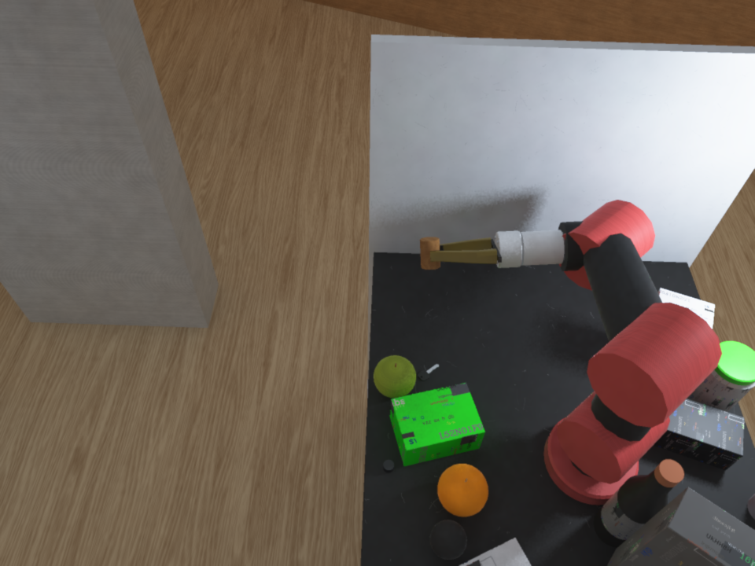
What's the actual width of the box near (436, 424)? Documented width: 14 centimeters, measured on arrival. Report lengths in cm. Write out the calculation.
Real size = 14.0 cm (given)
No estimate is needed, so the answer is 14.0 cm.
